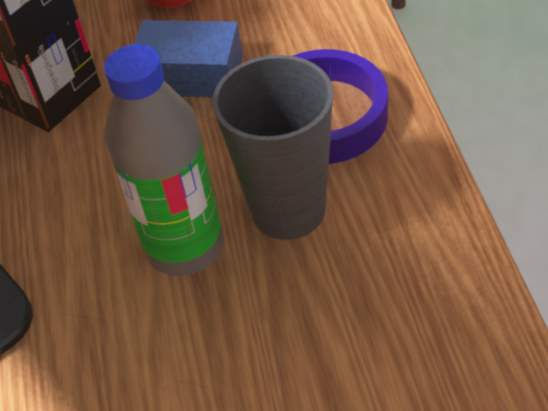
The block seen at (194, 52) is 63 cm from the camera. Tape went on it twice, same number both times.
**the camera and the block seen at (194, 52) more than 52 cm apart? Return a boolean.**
True

